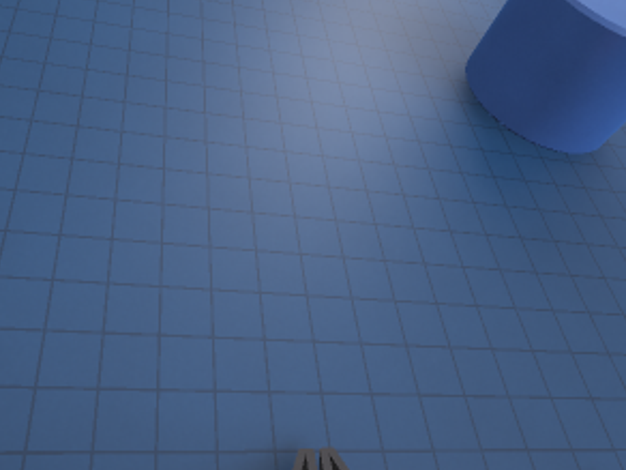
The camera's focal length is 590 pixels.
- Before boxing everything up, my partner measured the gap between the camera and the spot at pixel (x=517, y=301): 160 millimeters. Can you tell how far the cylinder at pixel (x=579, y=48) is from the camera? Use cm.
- 17.6 cm
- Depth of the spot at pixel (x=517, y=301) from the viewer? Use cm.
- 16 cm
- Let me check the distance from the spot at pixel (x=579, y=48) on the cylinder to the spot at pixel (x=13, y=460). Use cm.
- 17.4 cm
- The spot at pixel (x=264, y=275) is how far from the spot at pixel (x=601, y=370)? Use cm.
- 8.5 cm
